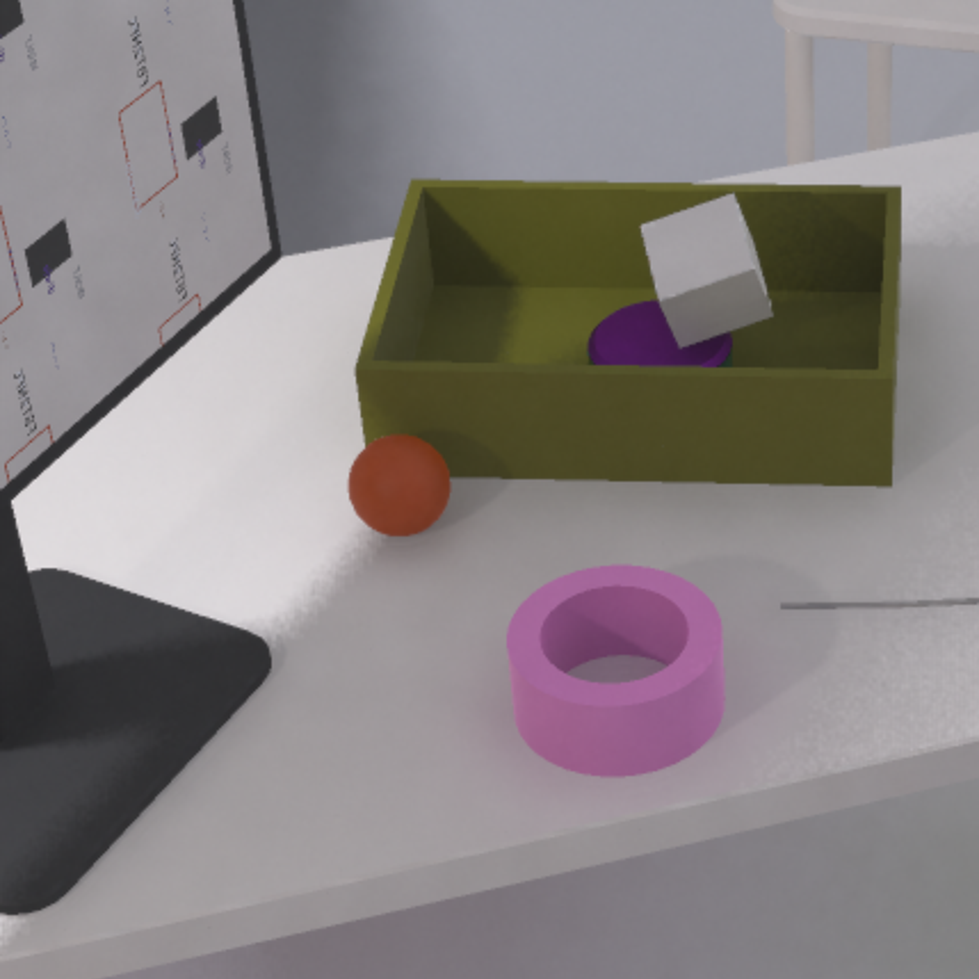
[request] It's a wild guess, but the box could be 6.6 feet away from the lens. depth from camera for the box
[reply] Approx. 5.3 feet
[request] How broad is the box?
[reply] Approx. 0.2 feet
